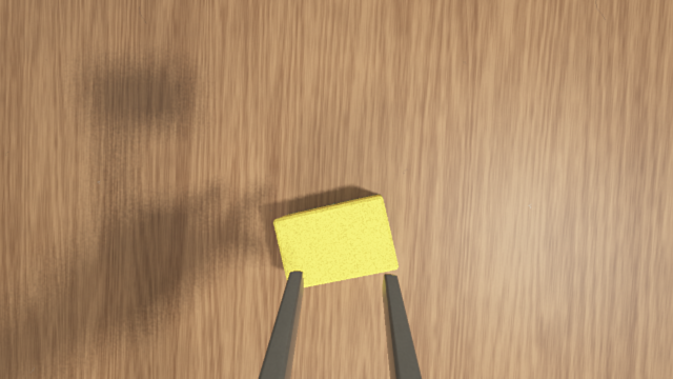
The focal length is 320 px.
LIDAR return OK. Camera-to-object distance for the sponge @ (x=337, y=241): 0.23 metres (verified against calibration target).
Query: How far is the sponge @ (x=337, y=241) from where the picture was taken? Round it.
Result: 0.23 metres from the camera.
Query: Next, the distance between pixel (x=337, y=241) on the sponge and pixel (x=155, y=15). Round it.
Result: 0.26 metres
